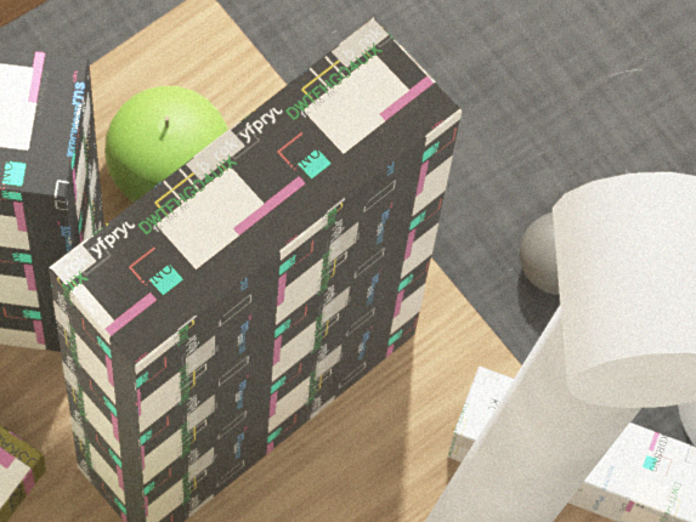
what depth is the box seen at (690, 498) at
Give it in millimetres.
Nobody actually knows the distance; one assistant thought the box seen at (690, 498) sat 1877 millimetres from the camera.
About 1400 millimetres.

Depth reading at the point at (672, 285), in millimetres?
About 835 millimetres.

